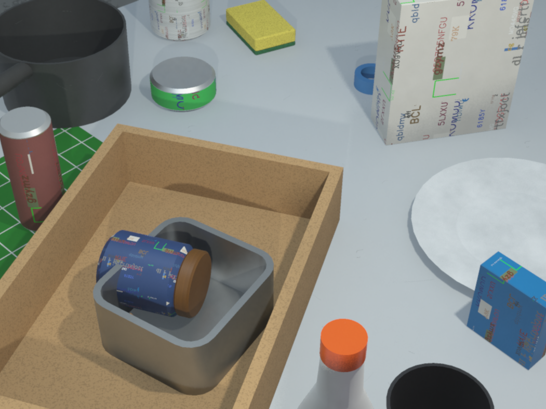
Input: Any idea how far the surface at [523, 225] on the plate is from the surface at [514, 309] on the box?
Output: 194 mm.
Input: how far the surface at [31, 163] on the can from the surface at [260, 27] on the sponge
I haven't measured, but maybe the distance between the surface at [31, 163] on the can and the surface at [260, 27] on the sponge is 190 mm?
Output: 467 mm.
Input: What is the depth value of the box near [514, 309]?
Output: 807 mm.
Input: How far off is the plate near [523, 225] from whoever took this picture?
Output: 977 mm.
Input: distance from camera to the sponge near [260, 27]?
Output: 1254 mm.
